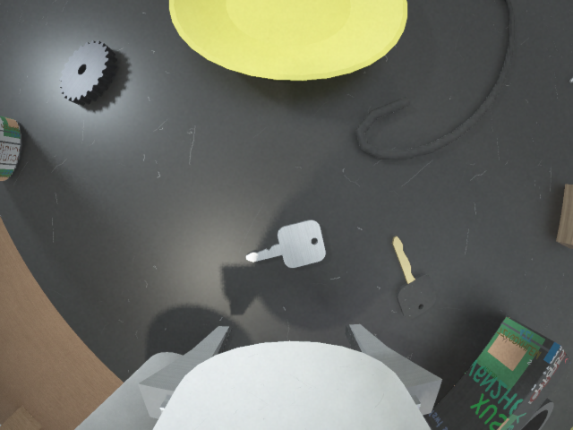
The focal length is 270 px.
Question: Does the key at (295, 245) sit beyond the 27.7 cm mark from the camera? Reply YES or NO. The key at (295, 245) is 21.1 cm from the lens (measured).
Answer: NO

